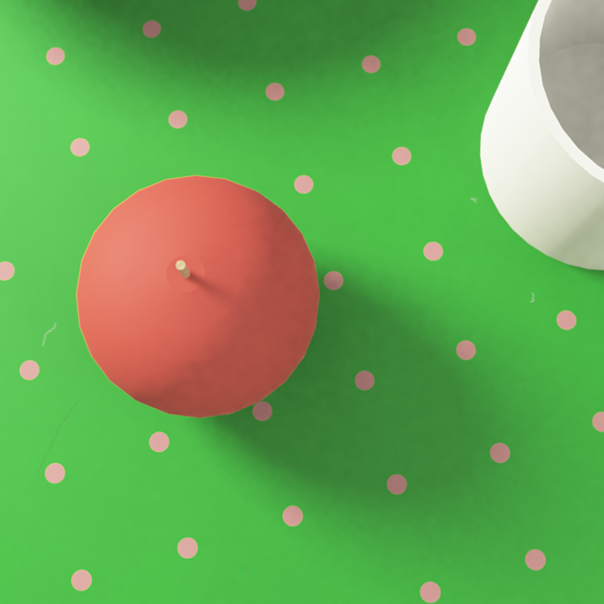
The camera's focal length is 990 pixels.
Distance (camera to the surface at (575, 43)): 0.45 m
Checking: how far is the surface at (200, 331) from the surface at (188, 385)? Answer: Roughly 0.02 m
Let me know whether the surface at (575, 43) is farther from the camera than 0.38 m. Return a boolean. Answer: True
